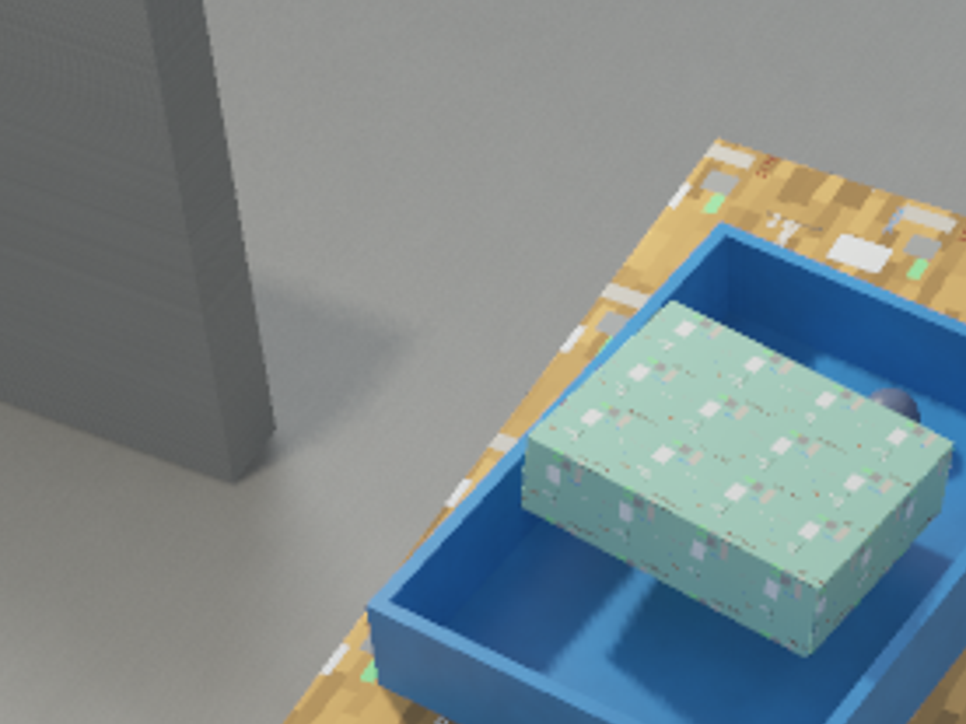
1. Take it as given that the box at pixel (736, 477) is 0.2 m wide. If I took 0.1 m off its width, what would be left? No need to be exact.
0.1 m
